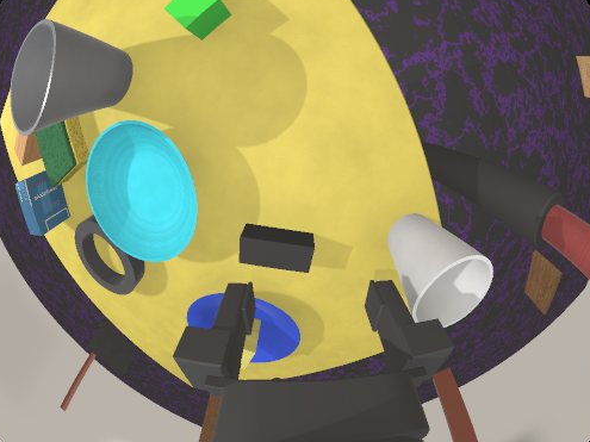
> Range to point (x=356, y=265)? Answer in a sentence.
Its depth is about 22.3 centimeters.
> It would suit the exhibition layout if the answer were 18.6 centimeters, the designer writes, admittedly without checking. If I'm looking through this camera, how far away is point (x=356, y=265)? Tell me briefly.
Maybe 22.3 centimeters.
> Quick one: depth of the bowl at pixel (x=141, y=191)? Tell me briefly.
Depth: 18.8 centimeters.
